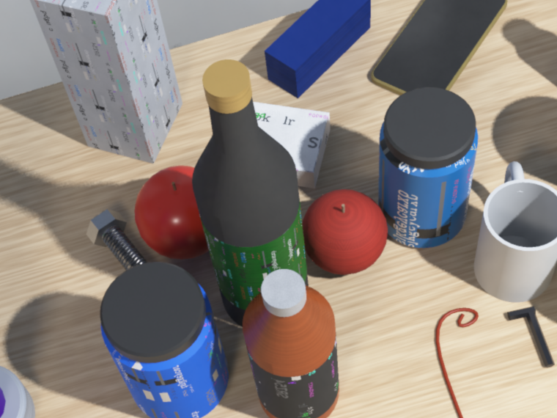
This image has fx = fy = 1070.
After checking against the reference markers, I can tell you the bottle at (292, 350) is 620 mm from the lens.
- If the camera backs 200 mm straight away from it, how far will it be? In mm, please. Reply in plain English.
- That would be 820 mm.
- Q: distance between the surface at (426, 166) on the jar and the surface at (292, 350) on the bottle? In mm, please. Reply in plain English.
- I get 156 mm.
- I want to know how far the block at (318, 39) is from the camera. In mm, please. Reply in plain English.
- The depth is 844 mm.
